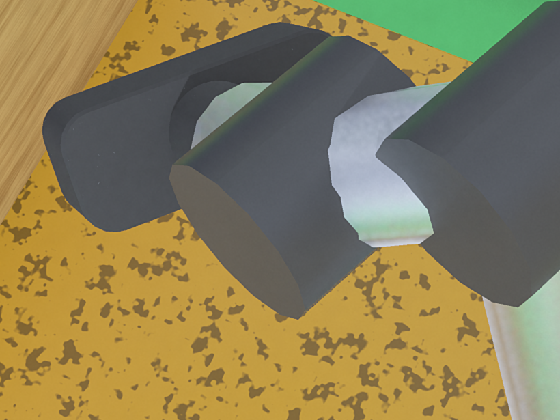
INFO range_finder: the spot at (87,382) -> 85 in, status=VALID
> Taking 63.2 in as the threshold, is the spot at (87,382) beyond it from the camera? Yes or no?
yes
